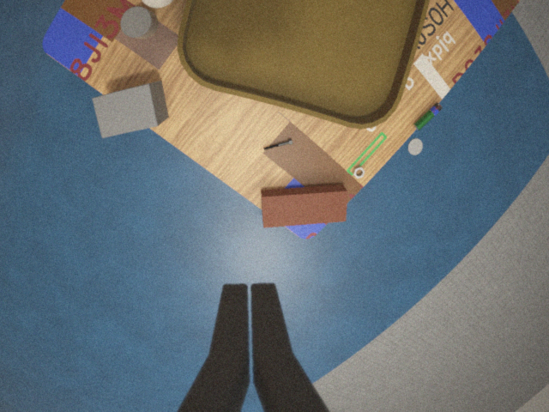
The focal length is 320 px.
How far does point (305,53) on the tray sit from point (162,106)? About 16.3 cm.
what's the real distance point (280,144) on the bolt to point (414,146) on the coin The distance is about 17.3 cm.
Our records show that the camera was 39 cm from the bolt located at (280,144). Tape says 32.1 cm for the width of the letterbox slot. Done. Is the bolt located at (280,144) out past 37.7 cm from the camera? Yes
